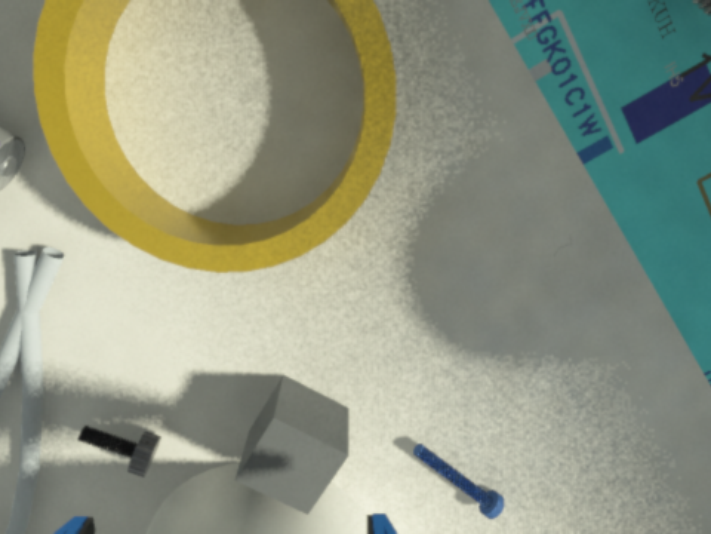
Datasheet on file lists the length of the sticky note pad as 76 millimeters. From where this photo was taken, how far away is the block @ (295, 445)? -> about 168 millimeters
